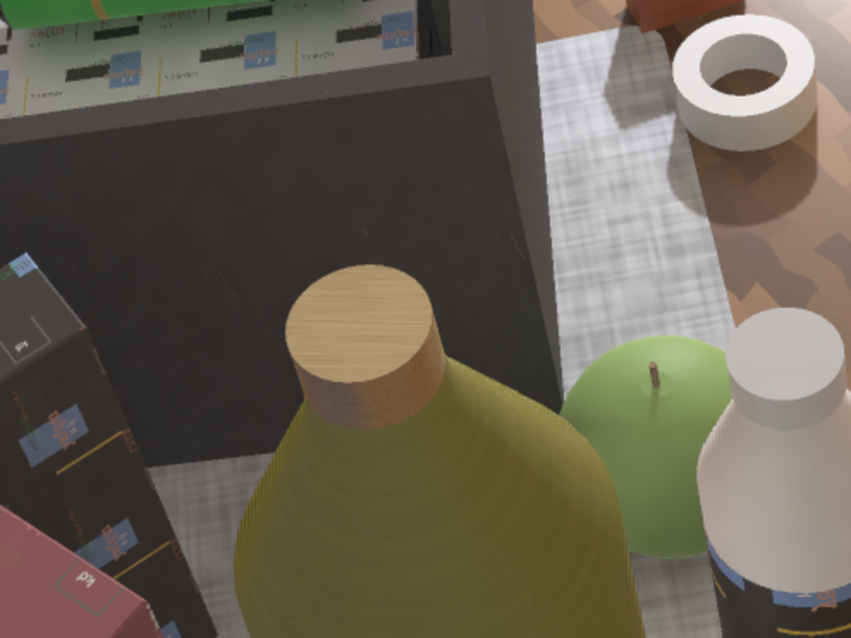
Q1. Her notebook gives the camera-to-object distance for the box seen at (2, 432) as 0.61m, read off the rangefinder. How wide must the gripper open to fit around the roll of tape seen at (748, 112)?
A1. 0.042m.

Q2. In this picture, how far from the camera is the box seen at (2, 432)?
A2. 0.61m.

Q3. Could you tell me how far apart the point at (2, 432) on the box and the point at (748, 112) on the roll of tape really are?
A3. 0.276m.

